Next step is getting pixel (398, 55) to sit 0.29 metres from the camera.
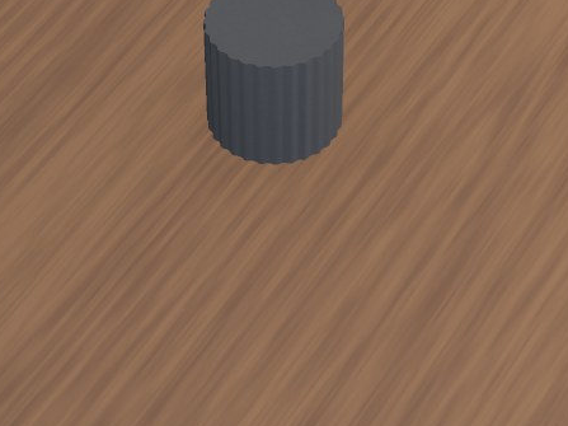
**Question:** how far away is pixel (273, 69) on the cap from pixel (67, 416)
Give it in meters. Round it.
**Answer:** approximately 0.07 metres

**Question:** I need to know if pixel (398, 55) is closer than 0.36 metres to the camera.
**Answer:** no

